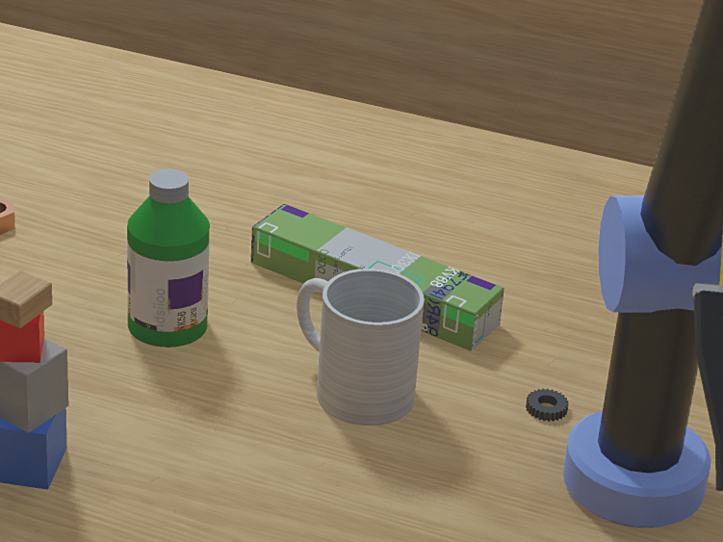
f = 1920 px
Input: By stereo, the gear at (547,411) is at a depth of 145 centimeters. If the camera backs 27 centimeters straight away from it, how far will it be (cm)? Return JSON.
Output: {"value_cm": 172}
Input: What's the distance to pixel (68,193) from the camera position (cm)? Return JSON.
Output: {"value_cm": 169}
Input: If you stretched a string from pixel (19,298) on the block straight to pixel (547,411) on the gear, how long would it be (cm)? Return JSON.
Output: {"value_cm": 42}
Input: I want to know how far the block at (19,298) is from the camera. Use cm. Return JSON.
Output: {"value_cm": 128}
